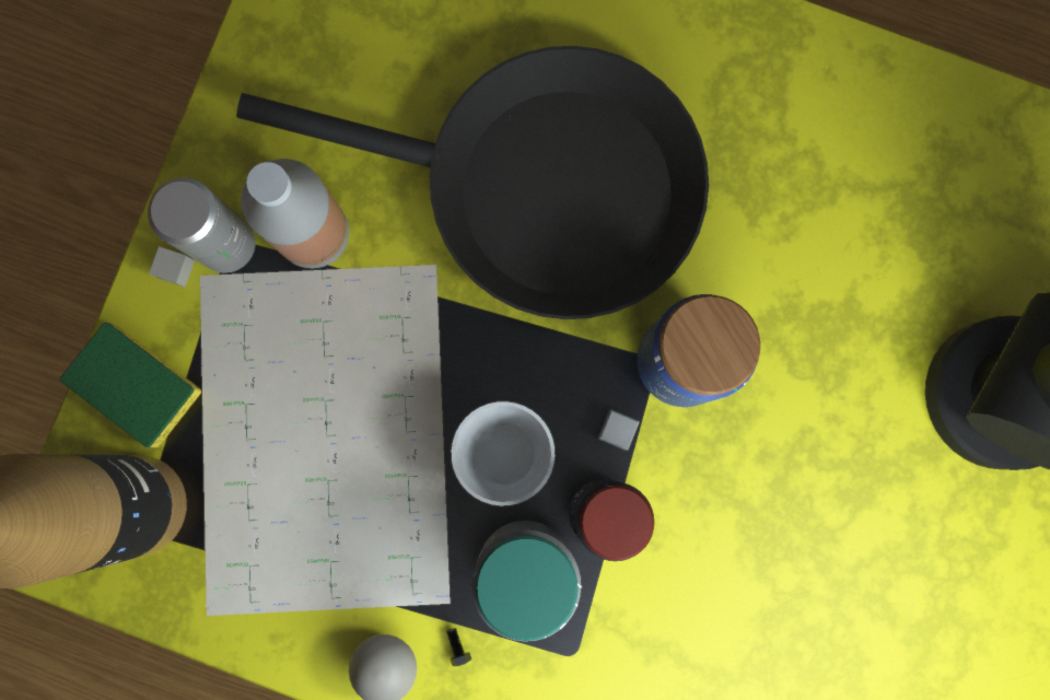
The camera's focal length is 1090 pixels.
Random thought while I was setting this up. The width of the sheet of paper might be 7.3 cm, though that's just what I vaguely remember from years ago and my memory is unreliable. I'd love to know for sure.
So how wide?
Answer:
Probably around 21 cm.
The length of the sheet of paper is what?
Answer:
Approximately 29.6 cm.
